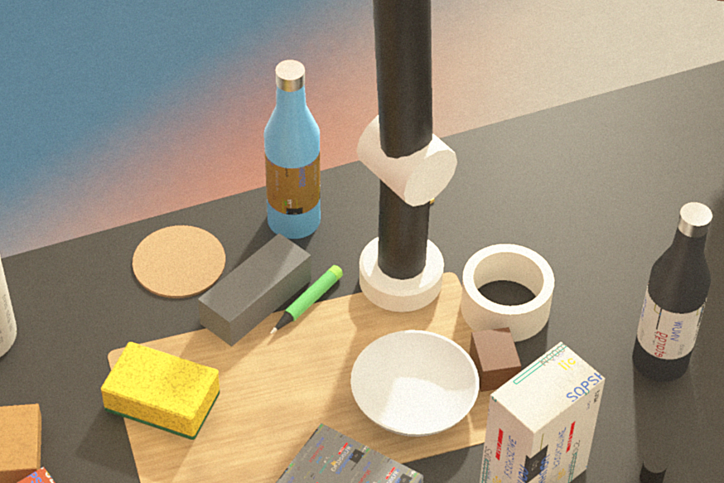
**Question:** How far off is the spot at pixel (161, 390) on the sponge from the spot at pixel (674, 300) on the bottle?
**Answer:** ~0.52 metres

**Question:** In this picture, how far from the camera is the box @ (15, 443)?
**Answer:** ~1.65 metres

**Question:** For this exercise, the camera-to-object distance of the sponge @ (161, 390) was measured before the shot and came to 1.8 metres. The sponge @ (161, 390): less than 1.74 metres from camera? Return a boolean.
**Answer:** false

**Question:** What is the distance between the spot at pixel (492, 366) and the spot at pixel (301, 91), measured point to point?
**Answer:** ~0.37 metres

